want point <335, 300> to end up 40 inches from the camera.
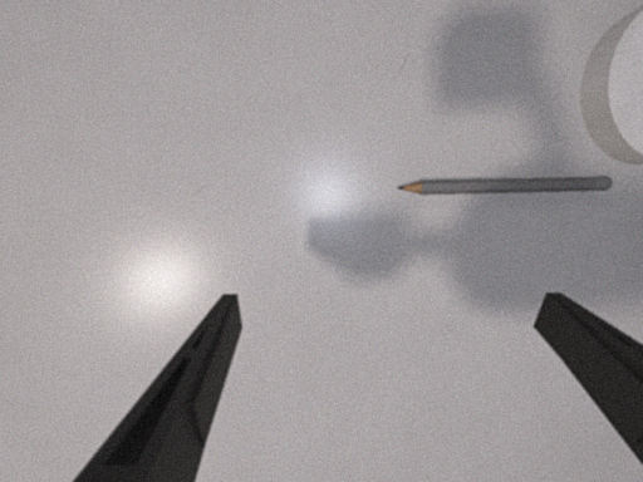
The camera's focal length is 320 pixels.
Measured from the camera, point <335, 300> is 7.6 inches away.
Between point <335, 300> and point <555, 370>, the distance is 6.3 inches.
